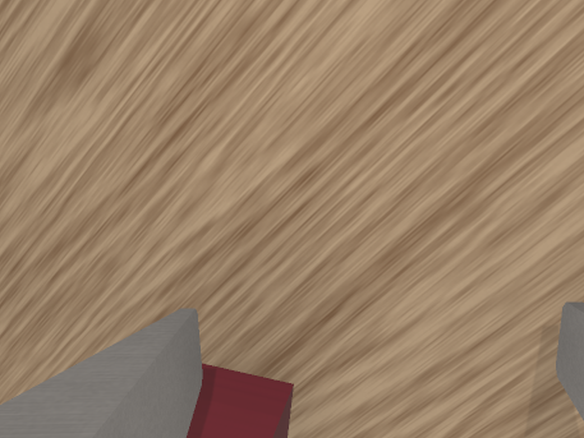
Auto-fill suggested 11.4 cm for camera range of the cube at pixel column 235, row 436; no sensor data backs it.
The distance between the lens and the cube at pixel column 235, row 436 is 10.1 cm.
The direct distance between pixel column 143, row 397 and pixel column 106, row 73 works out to 7 cm.
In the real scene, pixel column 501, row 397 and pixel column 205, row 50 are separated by 9.8 cm, point to point.
